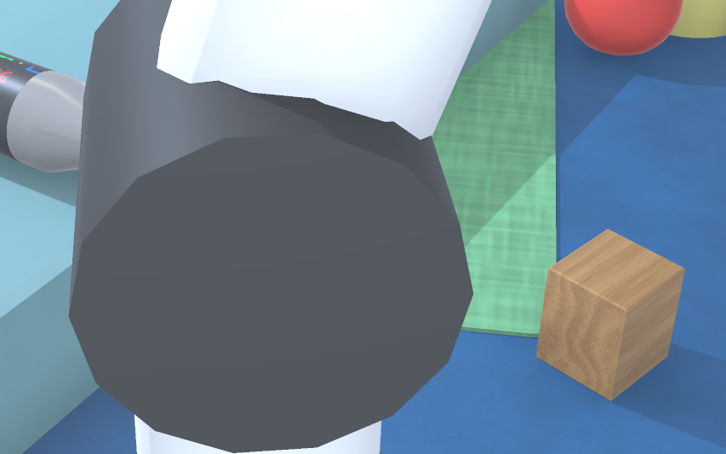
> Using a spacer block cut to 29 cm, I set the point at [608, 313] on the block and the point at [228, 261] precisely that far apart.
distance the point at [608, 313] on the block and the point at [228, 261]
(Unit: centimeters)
29cm
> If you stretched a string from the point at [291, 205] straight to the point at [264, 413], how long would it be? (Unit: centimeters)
7.1cm
